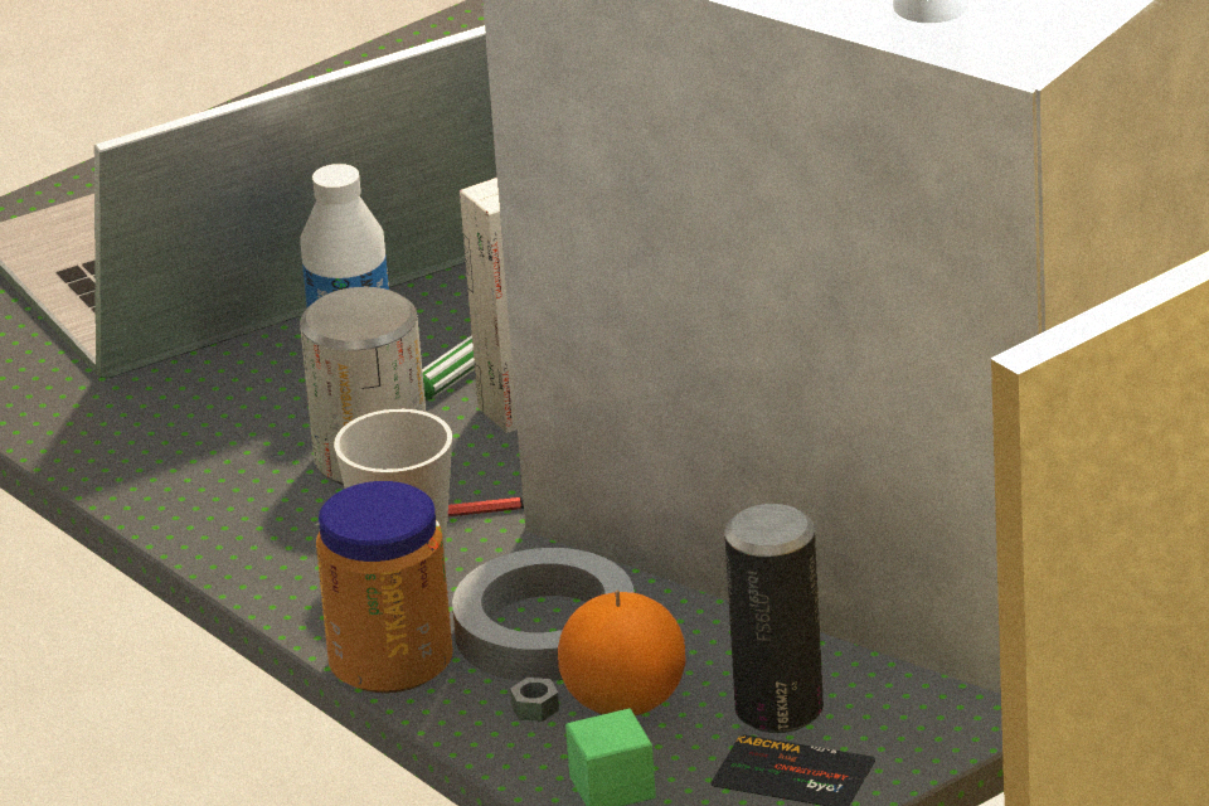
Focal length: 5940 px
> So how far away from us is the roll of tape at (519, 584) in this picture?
3.67 meters.
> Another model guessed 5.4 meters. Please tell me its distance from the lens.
3.67 meters.
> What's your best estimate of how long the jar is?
0.13 meters.
